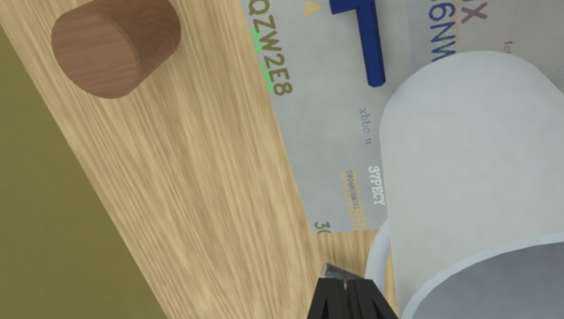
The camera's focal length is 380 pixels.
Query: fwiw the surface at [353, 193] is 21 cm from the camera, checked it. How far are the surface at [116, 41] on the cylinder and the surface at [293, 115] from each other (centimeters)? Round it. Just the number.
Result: 9
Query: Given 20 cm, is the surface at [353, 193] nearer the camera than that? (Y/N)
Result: N
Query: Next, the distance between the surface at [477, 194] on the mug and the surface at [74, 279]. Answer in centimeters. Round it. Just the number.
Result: 213
